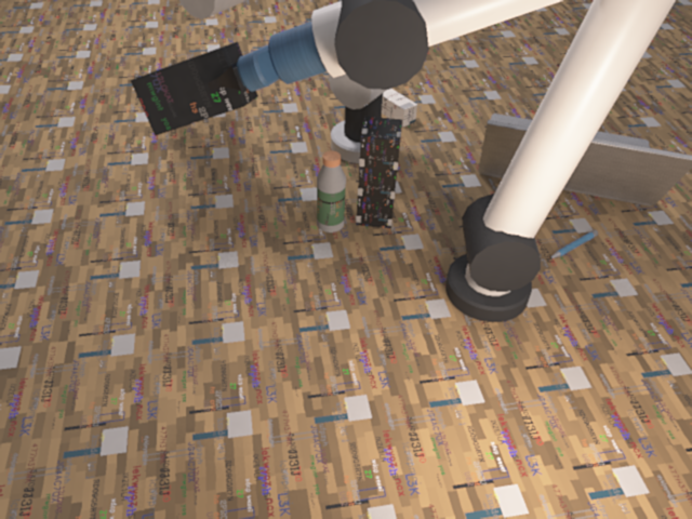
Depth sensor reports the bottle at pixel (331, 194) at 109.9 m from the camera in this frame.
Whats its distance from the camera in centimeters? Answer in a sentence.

109.9 m can't be right. It looks like about 109.9 cm.

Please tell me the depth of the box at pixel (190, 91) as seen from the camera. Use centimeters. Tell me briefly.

Somewhere near 78.9 cm.

